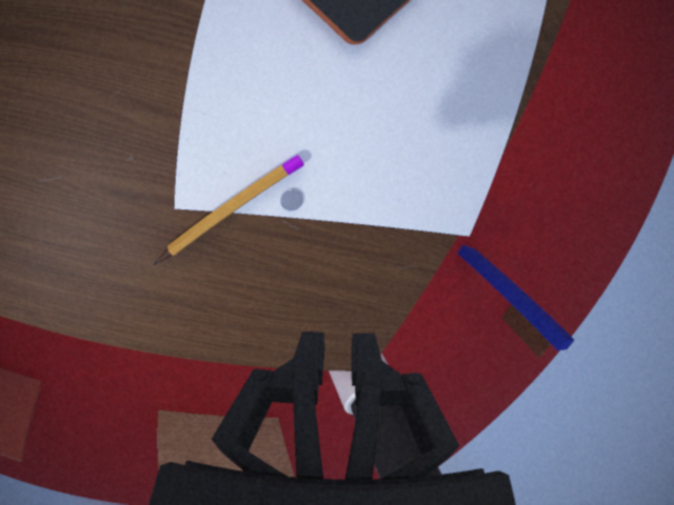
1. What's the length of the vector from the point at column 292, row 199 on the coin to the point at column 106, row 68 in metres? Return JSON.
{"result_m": 0.179}
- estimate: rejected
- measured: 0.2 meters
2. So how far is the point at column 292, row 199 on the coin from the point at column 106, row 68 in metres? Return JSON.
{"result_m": 0.2}
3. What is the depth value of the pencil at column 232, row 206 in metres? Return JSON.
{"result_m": 0.257}
